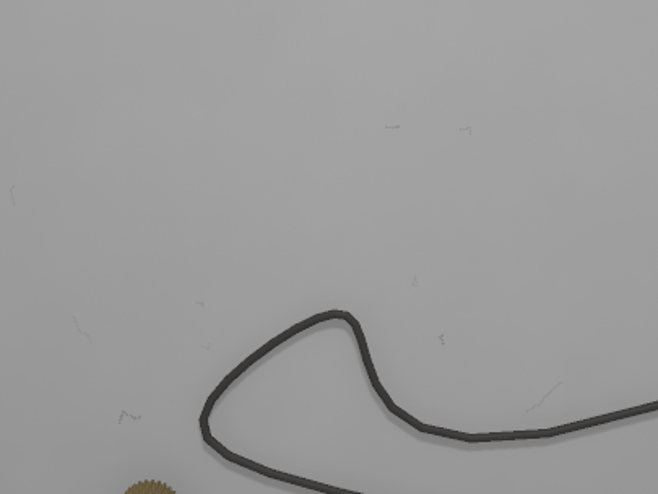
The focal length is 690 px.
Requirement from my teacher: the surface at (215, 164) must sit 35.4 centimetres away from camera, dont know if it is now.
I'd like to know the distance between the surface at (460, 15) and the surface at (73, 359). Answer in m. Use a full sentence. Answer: The surface at (460, 15) and the surface at (73, 359) are 0.204 m apart.
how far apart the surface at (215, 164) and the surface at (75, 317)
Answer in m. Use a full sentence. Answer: The vector from the surface at (215, 164) to the surface at (75, 317) has a length of 0.083 m.
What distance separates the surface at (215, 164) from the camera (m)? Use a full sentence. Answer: The distance from the camera to the surface at (215, 164) is 0.275 m.
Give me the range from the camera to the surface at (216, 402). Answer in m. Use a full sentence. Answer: The distance from the camera to the surface at (216, 402) is 0.287 m.
